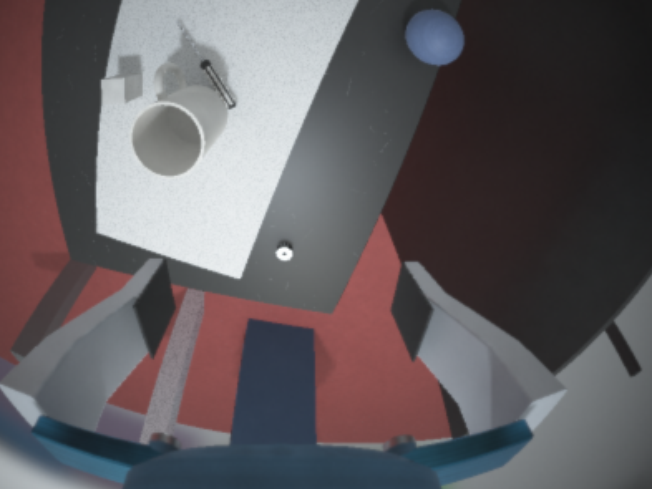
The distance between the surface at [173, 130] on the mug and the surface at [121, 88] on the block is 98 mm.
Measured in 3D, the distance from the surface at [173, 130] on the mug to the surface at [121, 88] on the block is 98 mm.
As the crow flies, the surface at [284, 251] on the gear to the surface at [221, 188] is 142 mm.
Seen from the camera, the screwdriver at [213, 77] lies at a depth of 315 mm.
